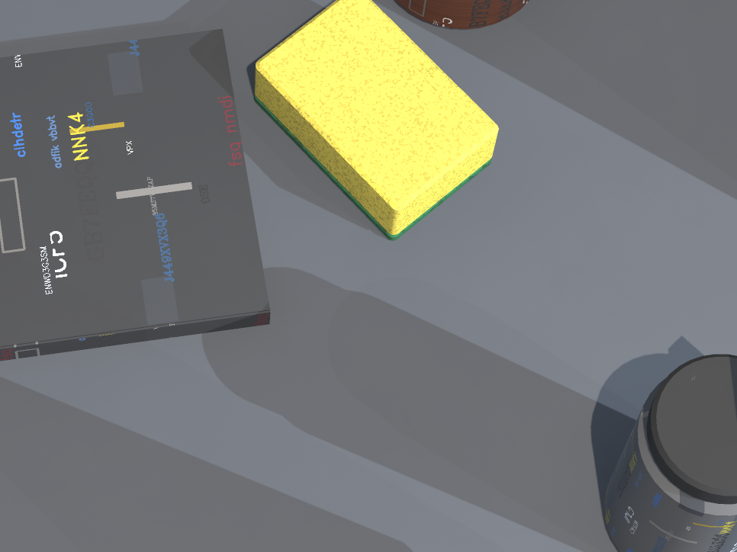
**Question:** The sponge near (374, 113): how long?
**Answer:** About 11cm

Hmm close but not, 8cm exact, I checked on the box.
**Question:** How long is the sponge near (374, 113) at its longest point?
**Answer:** 8cm

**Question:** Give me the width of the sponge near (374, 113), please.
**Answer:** About 5cm

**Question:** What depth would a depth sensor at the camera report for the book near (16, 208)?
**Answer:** About 92cm

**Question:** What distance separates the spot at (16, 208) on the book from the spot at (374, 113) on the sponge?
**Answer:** About 13cm

